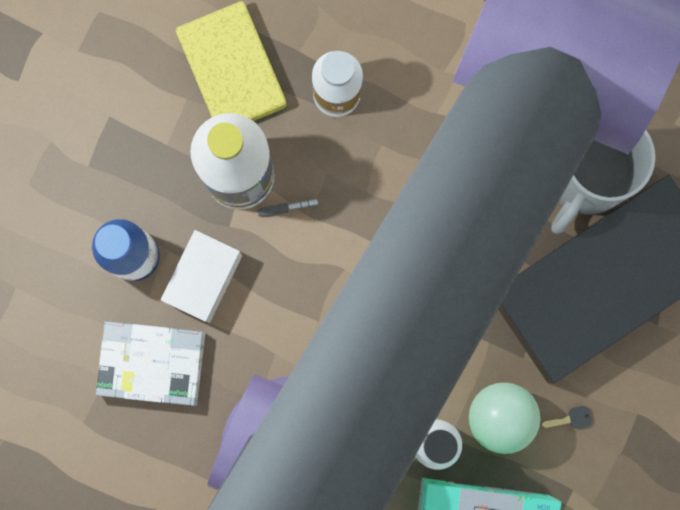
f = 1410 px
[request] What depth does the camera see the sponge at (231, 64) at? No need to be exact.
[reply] About 137 cm.
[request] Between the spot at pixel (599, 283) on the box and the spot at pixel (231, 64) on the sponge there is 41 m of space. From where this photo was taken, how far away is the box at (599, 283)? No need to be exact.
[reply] Maybe 134 cm.
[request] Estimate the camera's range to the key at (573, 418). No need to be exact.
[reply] It's roughly 137 cm from the lens.
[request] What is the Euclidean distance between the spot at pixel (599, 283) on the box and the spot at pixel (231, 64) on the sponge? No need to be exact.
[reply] Roughly 41 cm. The 41 m figure must have the wrong number or unit.
